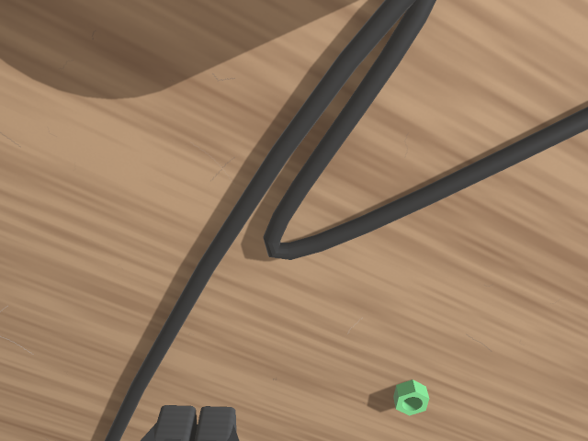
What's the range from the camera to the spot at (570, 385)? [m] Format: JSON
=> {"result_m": 0.23}
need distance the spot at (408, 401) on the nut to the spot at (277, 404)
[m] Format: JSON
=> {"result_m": 0.057}
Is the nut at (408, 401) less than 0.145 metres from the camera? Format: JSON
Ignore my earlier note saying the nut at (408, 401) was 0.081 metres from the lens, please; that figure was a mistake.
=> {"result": false}
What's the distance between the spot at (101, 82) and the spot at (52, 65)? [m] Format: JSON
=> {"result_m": 0.014}
